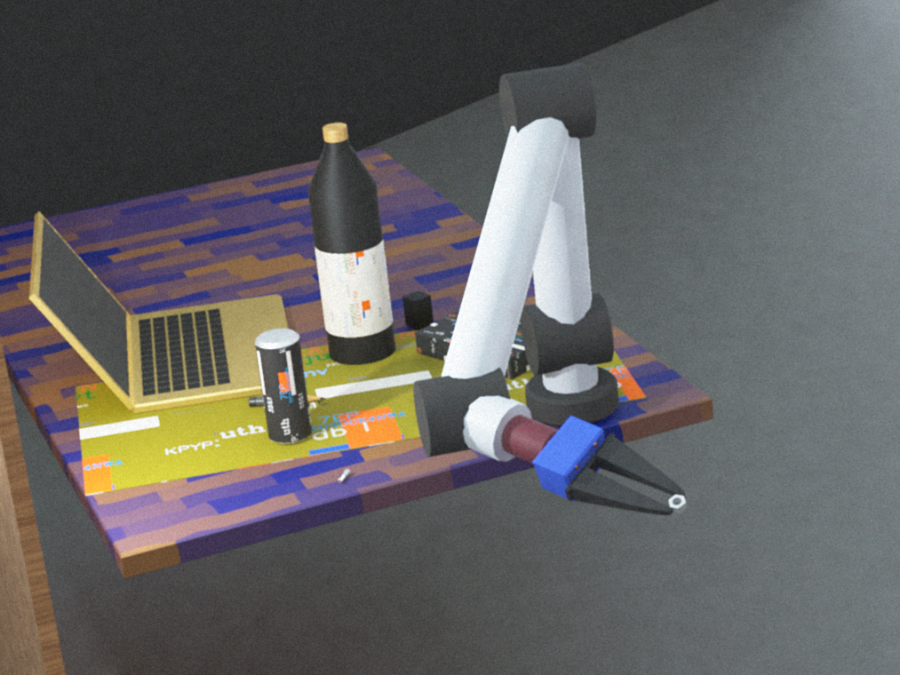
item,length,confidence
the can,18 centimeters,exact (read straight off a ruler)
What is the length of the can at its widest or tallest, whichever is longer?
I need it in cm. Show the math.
True size ≈ 18.0 cm, as given
There's nothing to calculate: the length is 18.0 cm.
